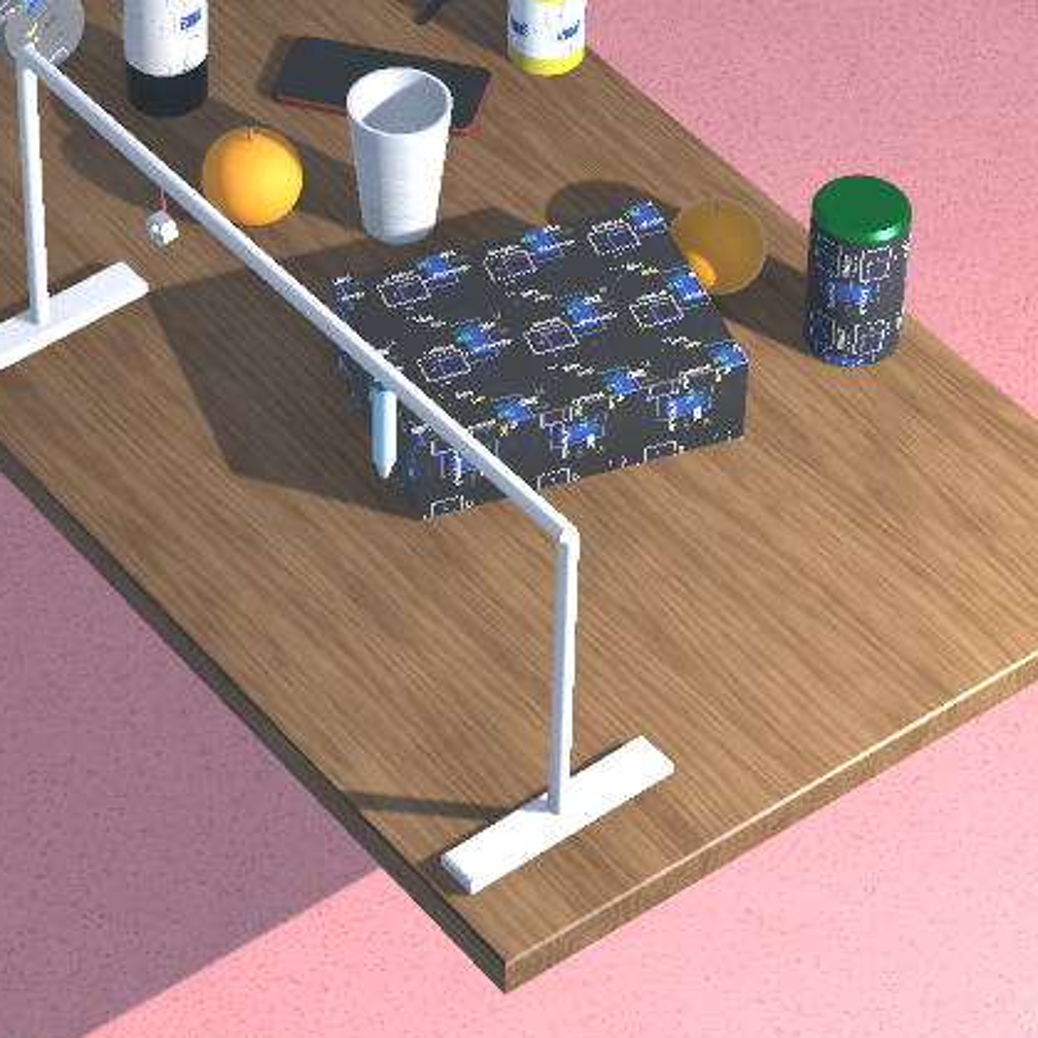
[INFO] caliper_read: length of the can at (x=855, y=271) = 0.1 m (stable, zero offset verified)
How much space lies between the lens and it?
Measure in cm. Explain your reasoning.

True size = 10.0 cm (your figure)
Edge pixels: (849, 365), (864, 177)
Size in the image = √((864 − 849)² + (365 − 177)²) = 189 px
Focal length ≈ 5060 px
Distance from the camera = focal length × true size ÷ size in the image = 5060 × 10.0 ÷ 189 = 267.7 cm
